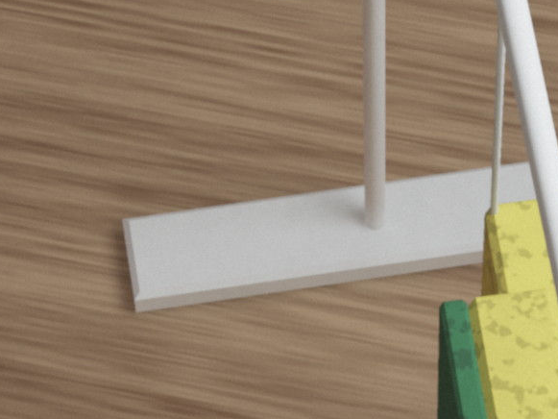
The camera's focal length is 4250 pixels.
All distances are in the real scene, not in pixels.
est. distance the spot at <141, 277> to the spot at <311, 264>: 5.4 cm.
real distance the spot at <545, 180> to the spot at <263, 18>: 54.9 cm.
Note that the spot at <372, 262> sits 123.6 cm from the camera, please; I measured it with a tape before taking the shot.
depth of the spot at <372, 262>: 123.6 cm.
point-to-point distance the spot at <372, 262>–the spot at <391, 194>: 2.3 cm.
